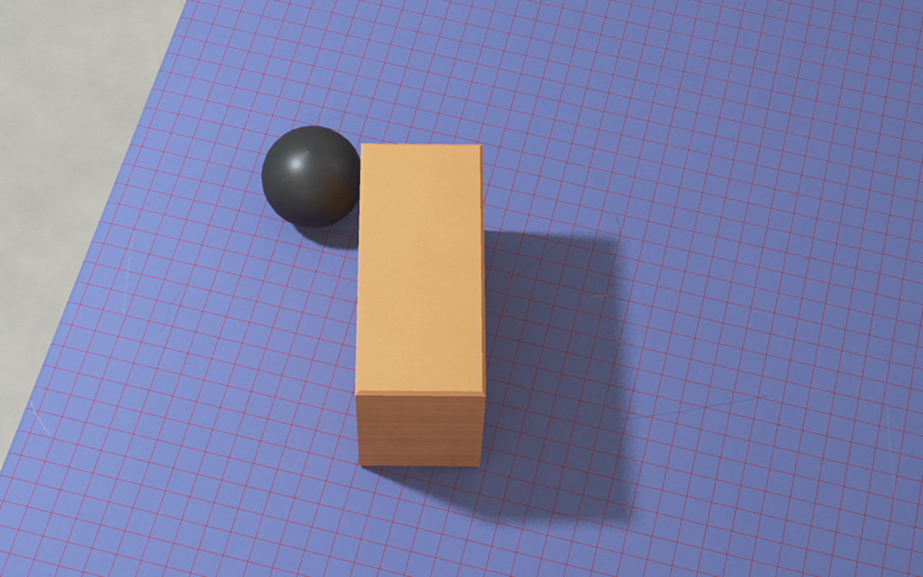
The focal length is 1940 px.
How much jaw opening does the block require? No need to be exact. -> Approximately 5 centimeters.
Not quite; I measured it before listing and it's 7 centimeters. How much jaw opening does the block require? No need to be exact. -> 7 centimeters.
